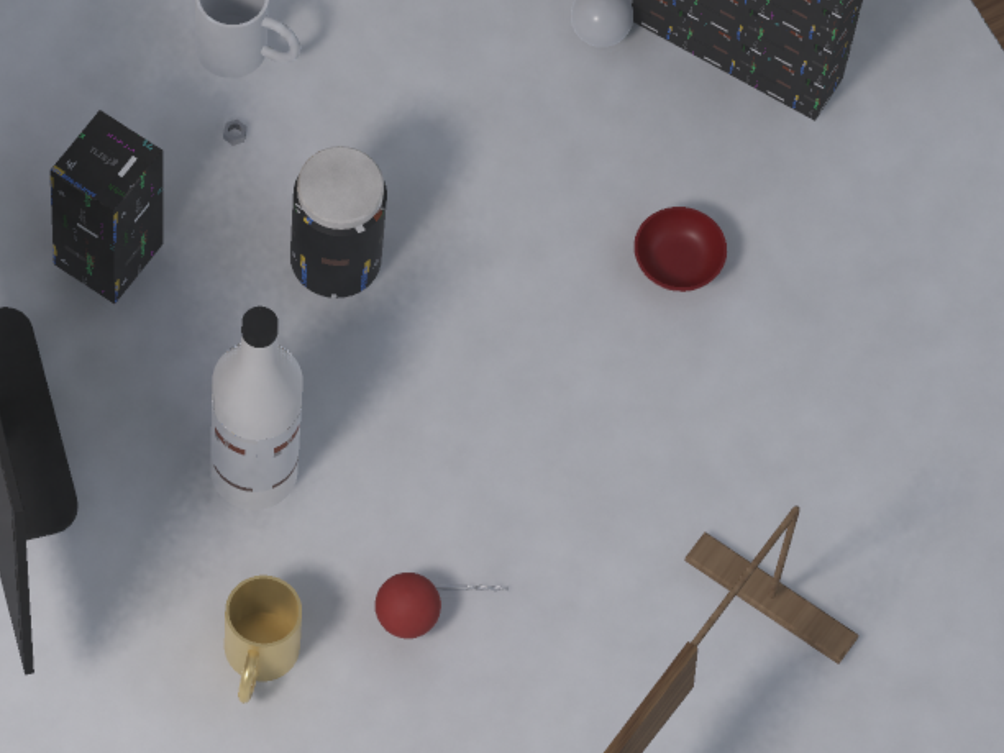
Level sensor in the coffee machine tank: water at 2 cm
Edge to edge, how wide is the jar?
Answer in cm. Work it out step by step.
Distance from the camera ~ 443.6 cm
Edges: (293, 218), (383, 225)
Span in the image = sqrt((383 - 293)**2 + (225 - 218)**2) = 90 px
Focal length ~ 5140 px
True span = distance from the camera * span in the image / focal length = 443.6 * 90 / 5140 = 7.8 cm
